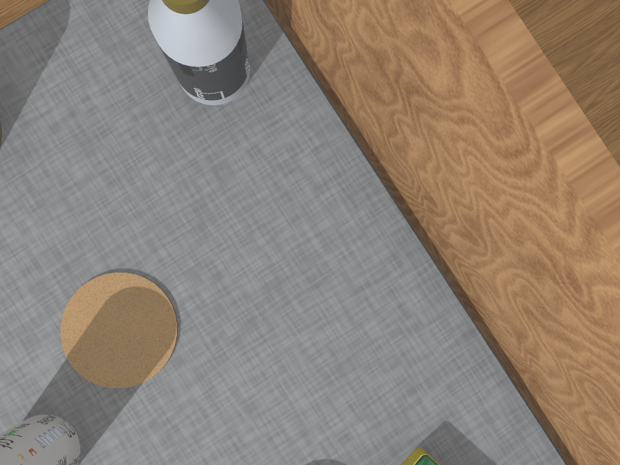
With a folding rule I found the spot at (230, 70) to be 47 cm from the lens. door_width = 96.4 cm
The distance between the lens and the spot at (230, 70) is 47 cm.
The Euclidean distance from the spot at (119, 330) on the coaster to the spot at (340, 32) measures 27.2 cm.
